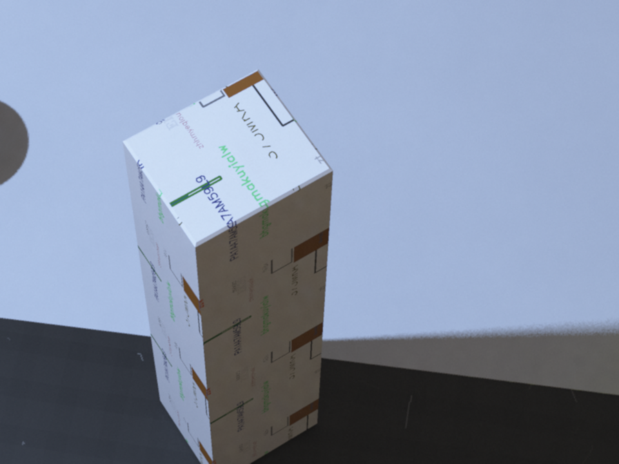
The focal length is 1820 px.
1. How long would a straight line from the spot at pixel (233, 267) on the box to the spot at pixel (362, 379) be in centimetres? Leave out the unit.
17.9
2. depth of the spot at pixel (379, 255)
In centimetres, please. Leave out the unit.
70.5
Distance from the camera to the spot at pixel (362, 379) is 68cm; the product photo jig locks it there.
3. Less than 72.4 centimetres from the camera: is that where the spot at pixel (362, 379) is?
yes
